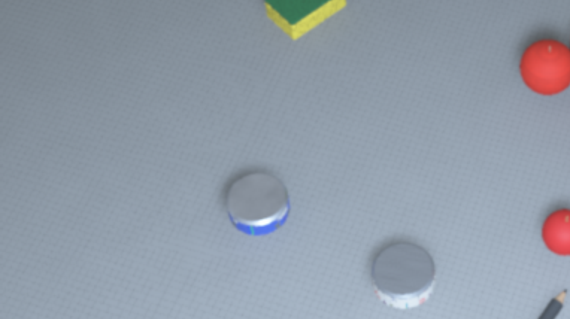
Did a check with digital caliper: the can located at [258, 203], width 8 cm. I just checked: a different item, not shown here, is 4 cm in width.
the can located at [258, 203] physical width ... 8 cm
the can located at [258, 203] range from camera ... 182 cm
